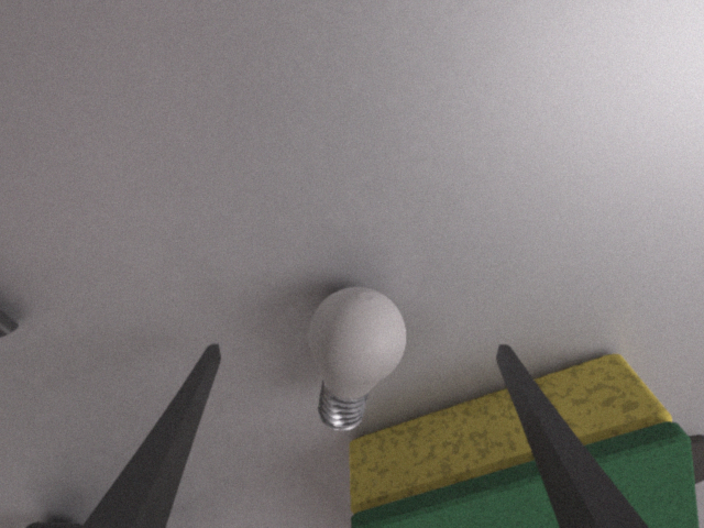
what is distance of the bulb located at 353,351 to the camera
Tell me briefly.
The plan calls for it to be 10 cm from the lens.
9.9 cm from the camera.
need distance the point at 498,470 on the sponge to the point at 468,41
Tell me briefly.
Close to 11.1 cm.
